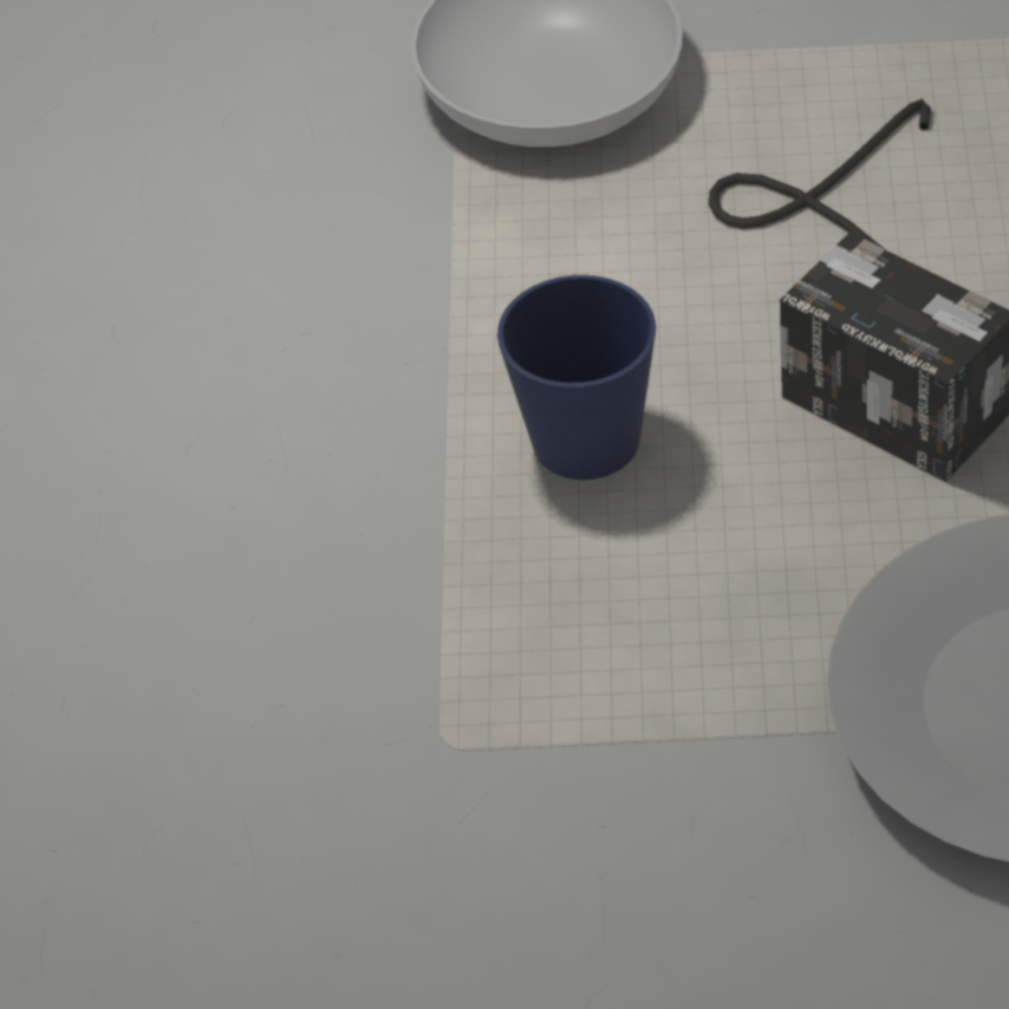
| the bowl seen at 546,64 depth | 7 feet |
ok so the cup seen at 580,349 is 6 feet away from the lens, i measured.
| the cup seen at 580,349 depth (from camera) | 6 feet |
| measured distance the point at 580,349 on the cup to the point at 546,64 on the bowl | 1 foot |
